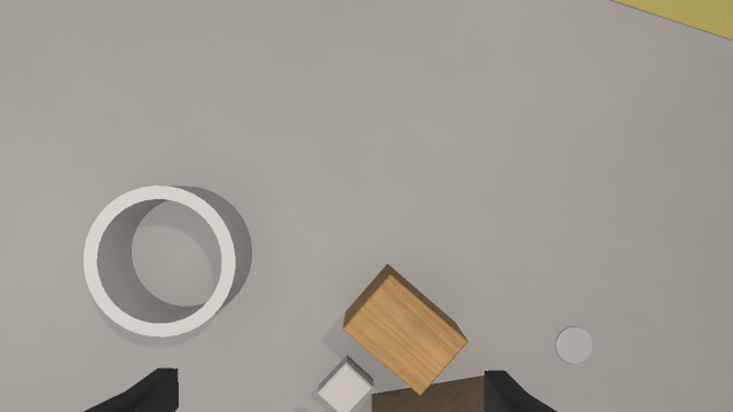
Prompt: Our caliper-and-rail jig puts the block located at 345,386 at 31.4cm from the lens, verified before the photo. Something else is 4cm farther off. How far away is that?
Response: 35.4cm

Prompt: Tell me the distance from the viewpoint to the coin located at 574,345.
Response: 32.8cm

